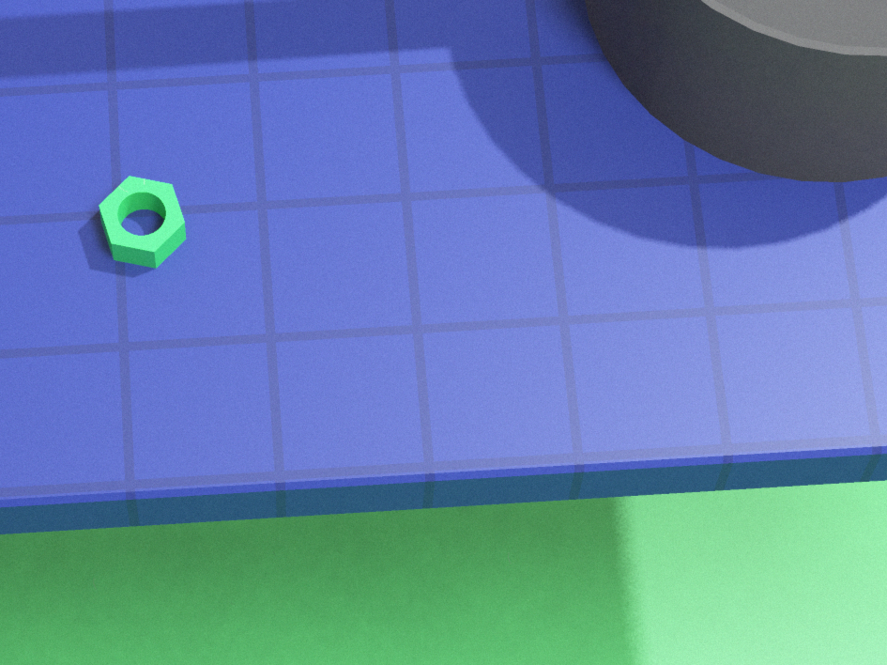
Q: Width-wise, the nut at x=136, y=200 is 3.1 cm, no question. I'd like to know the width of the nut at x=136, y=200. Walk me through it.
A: Physical size = 3.1 cm (your figure)
Answer: 3.1 cm
